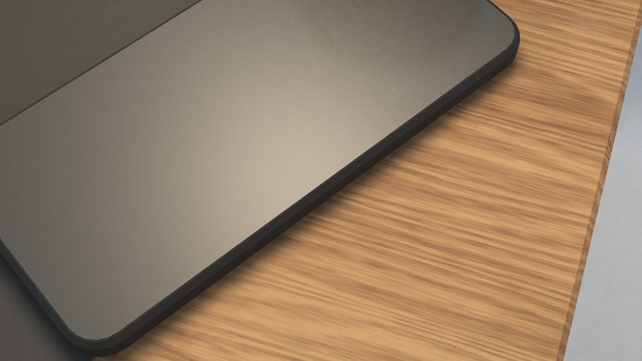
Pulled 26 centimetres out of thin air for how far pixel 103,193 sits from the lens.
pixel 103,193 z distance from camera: 27 centimetres
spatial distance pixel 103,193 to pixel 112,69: 4 centimetres
